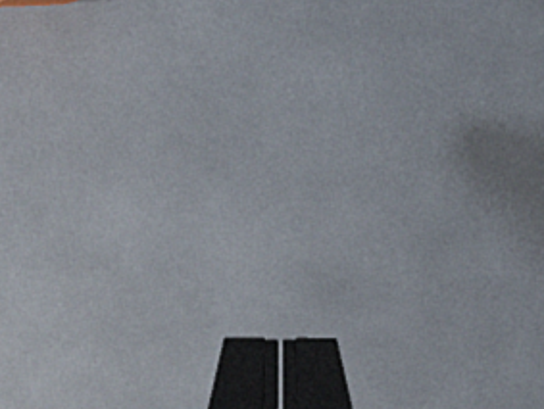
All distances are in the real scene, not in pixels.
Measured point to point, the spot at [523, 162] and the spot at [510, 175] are 0.4in apart.
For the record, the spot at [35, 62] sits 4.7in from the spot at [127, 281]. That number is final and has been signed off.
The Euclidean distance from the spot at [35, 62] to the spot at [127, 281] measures 4.7in.
